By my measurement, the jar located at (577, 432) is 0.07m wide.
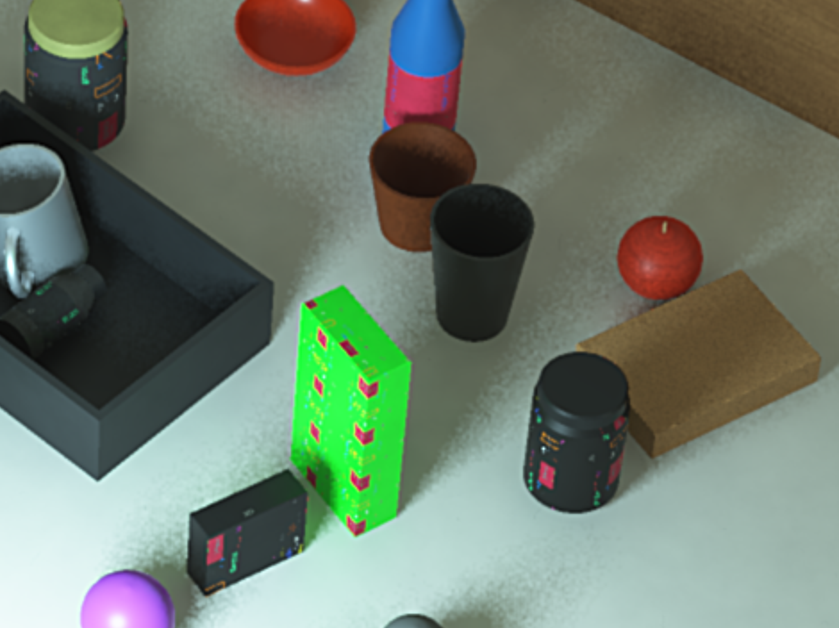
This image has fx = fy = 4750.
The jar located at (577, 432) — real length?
0.13m.

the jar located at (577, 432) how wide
0.07m.

